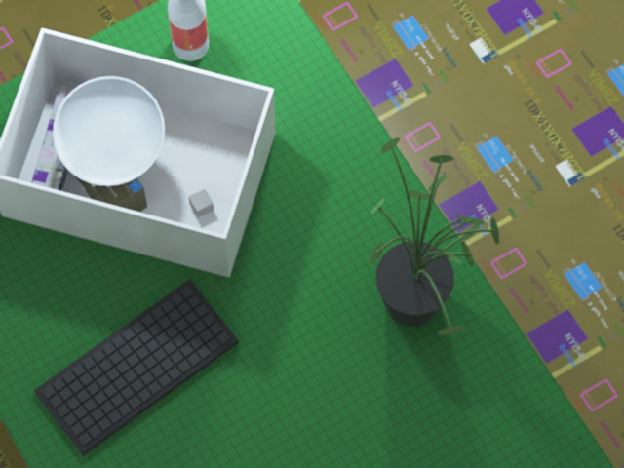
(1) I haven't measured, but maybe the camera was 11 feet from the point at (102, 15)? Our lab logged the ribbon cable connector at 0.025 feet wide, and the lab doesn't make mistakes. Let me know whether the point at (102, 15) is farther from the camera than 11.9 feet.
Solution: yes
